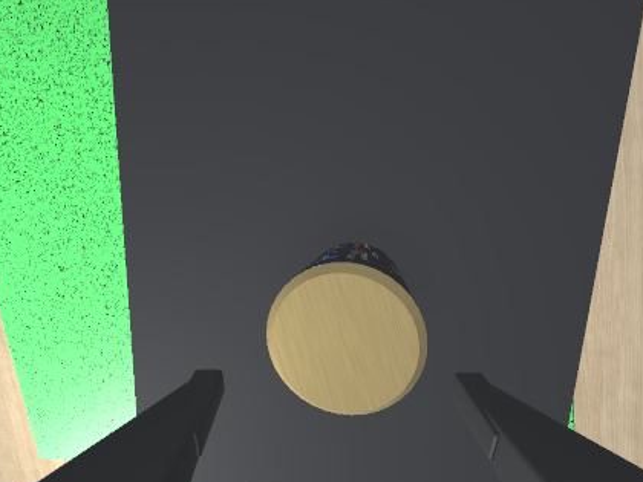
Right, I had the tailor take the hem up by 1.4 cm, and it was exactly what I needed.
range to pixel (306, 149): 23.5 cm
